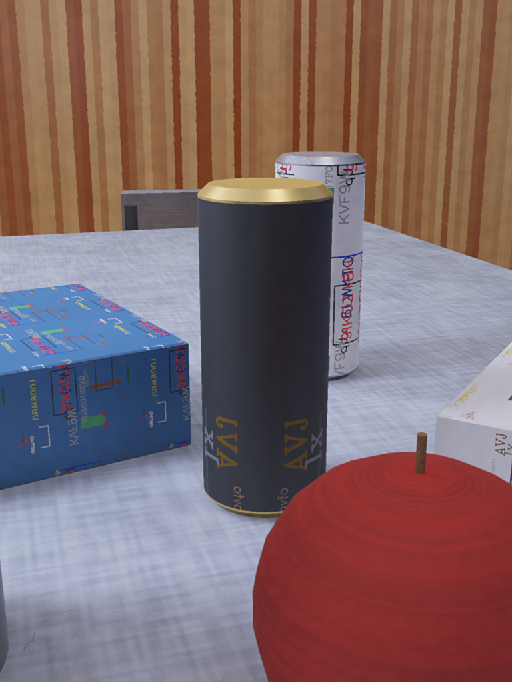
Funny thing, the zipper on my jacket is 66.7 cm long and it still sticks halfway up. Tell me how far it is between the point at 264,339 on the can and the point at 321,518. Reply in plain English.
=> Somewhere around 12.4 cm.
